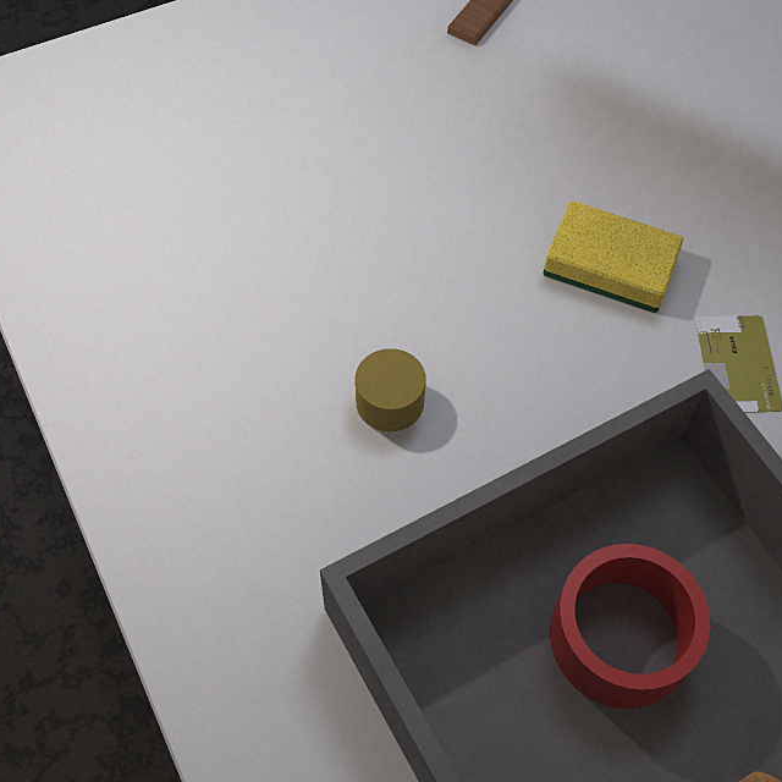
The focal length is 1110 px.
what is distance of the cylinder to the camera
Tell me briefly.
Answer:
Maybe 79 cm.
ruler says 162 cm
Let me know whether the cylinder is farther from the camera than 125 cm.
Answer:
yes
